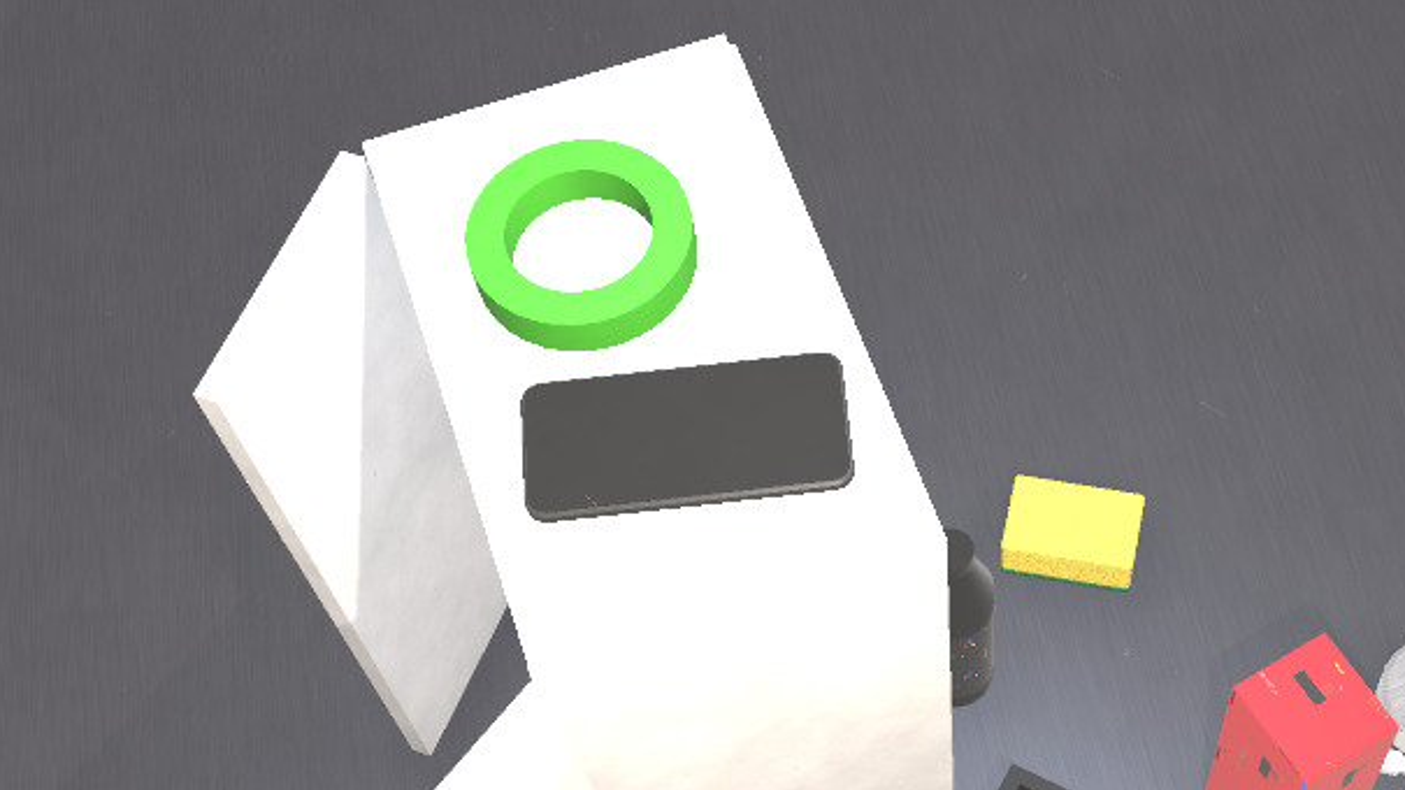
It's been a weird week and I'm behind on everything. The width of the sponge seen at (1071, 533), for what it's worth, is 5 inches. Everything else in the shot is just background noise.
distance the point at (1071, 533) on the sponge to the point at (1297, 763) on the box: 17 inches.
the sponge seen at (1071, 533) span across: 5 inches.
